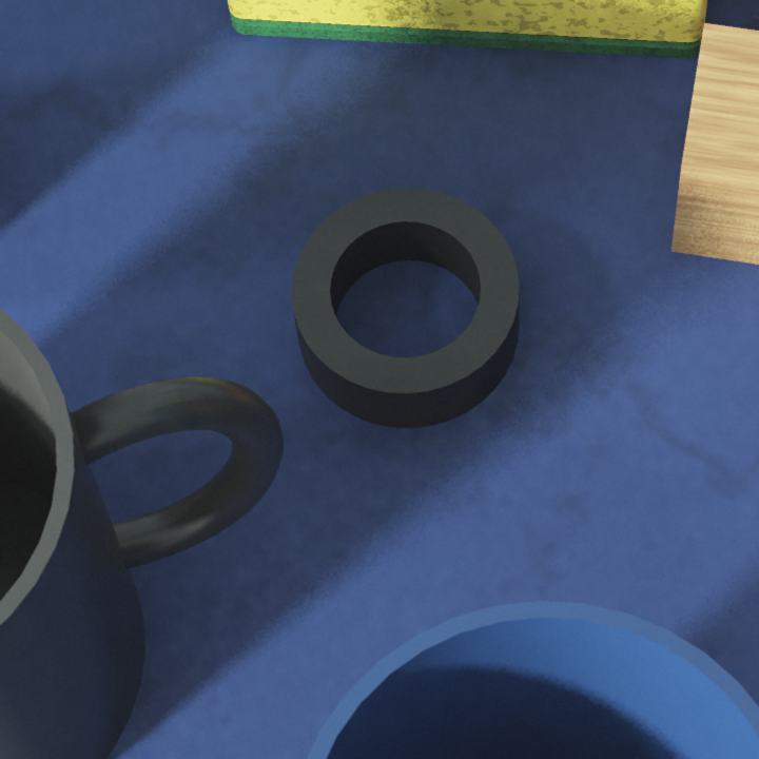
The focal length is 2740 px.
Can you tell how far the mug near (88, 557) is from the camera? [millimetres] 496 millimetres
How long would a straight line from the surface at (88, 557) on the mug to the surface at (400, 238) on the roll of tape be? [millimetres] 129 millimetres
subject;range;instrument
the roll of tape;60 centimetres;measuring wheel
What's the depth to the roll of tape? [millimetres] 600 millimetres
